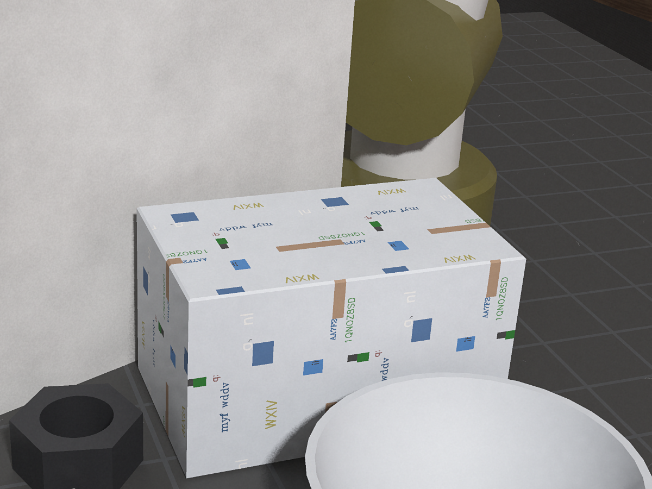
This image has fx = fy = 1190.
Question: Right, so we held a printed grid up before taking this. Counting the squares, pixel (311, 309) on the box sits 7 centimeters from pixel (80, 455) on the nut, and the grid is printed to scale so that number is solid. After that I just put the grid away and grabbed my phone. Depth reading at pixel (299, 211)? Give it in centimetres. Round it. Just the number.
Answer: 35

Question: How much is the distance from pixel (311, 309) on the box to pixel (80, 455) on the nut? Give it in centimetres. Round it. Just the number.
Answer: 7

